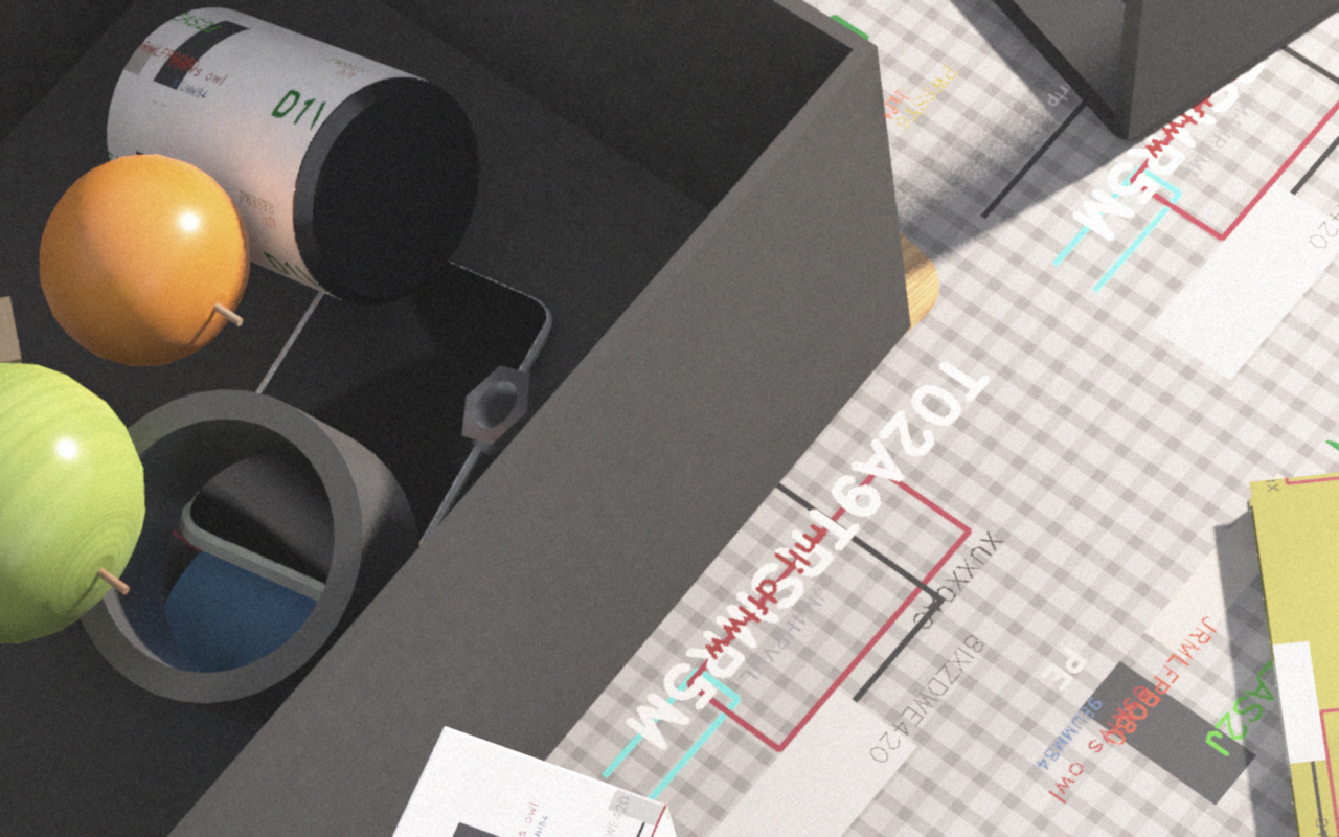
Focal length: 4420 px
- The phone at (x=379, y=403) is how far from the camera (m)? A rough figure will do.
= 1.4
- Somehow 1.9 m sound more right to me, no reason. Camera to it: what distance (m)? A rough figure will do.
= 1.4
